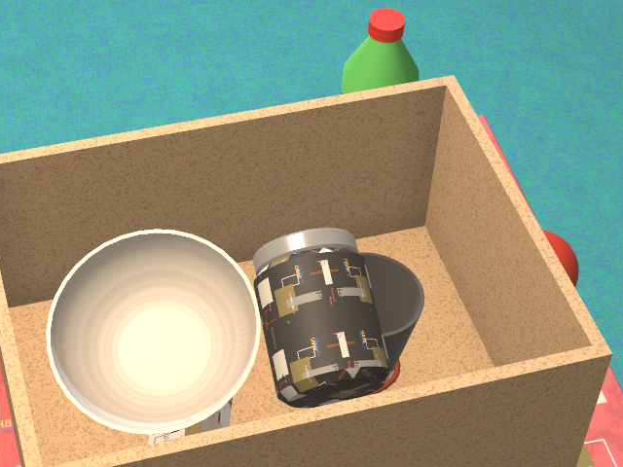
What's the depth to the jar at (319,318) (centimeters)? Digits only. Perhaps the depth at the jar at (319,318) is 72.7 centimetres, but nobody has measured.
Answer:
97.7
